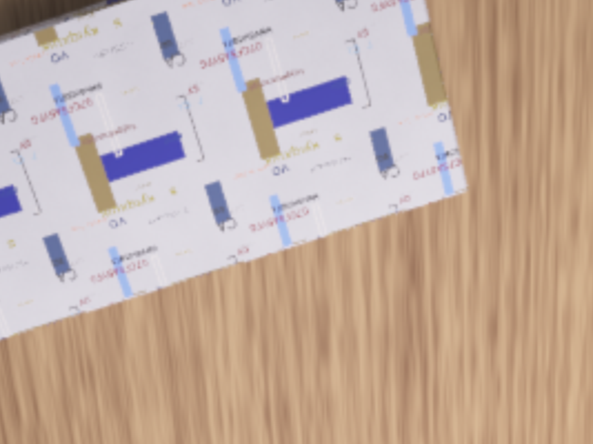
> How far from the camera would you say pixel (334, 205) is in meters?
0.324 metres
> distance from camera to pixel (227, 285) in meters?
0.349 metres
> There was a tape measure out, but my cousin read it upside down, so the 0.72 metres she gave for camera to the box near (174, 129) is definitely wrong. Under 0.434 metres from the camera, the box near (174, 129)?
yes
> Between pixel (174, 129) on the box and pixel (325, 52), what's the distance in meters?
0.048 metres
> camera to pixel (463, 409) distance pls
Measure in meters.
0.373 metres
